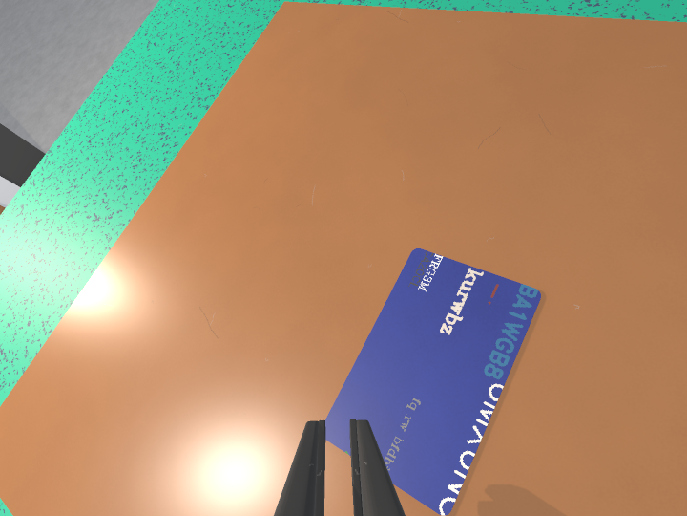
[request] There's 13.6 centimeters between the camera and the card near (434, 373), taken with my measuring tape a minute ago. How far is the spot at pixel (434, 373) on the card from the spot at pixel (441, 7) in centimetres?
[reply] 17 centimeters
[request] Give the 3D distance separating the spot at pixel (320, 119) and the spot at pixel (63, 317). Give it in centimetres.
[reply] It comes to 15.3 centimeters.
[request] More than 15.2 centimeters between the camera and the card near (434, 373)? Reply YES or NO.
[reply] NO
